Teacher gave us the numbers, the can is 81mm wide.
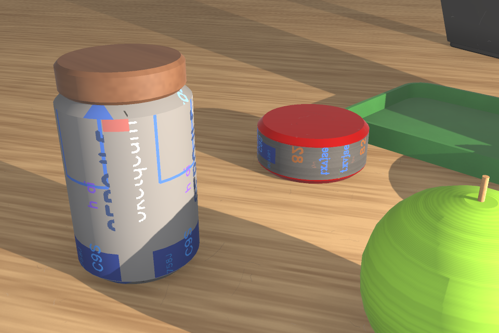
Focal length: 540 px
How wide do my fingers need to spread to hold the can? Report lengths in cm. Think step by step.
Actual size ≈ 8.1 cm (from the question)
So the width is 8.1 cm.
